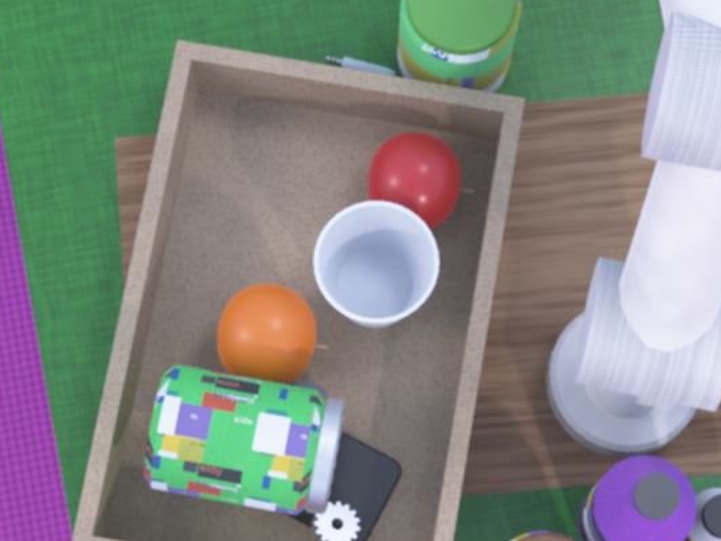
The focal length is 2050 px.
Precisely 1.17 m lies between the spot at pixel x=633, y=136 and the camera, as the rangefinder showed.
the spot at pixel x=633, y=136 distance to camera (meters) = 1.17
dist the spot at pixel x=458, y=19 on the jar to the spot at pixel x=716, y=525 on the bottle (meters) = 0.29
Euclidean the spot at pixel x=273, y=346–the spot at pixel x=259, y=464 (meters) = 0.07
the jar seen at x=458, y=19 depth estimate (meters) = 1.08
